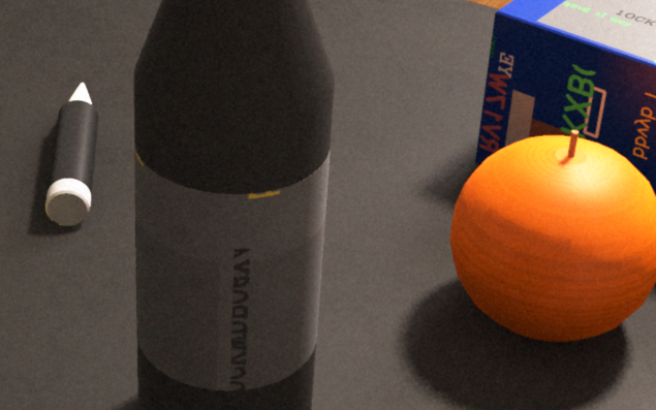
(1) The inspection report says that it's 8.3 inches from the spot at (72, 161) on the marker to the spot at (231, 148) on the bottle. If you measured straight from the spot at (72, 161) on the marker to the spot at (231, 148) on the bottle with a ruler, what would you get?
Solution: 8.3 inches
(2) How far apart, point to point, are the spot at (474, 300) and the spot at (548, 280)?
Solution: roughly 1.5 inches
